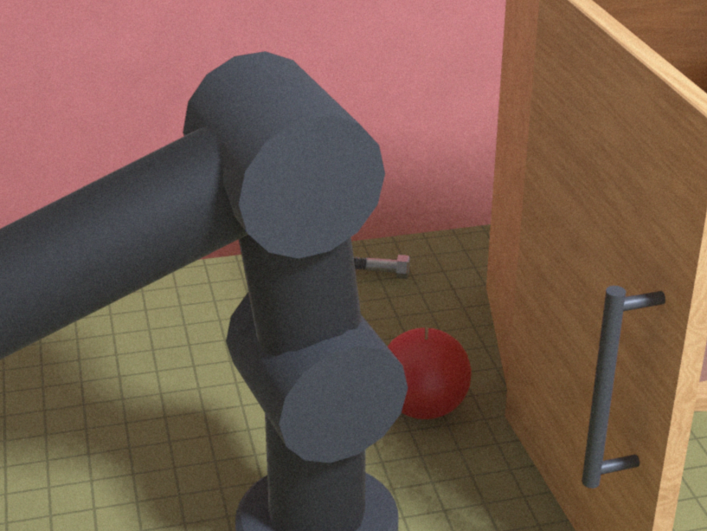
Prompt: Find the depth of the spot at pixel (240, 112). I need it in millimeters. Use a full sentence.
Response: The depth of the spot at pixel (240, 112) is 688 mm.

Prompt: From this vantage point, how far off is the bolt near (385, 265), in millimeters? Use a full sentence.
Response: The depth at the bolt near (385, 265) is 1178 mm.

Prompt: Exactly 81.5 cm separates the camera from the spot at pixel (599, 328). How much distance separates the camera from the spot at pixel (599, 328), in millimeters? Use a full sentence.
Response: The distance between the lens and the spot at pixel (599, 328) is 815 mm.

